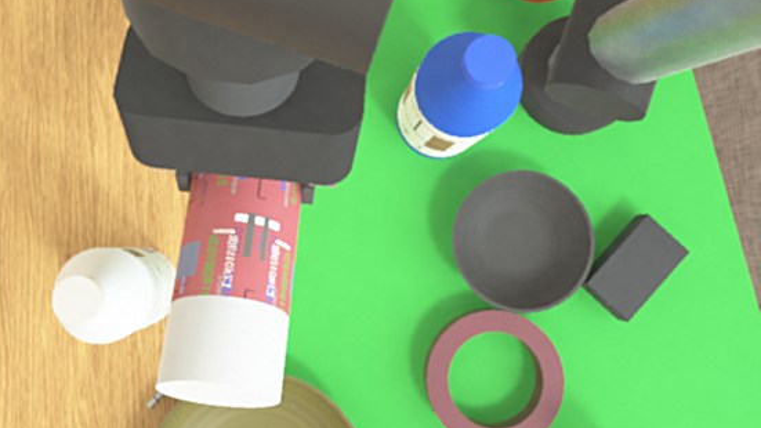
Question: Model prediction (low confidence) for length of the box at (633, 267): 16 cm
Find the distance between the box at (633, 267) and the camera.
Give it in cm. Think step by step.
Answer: Actual size: about 7.9 cm
Edge pixels: (601, 303), (665, 231)
Size in the image = sqrt((665 - 601)^2 + (303 - 231)^2) = 96 px
Focal length: about 820 px
Distance from the camera = focal length * actual size / size in the image = 820 * 7.9 / 96 = 67.5 cm
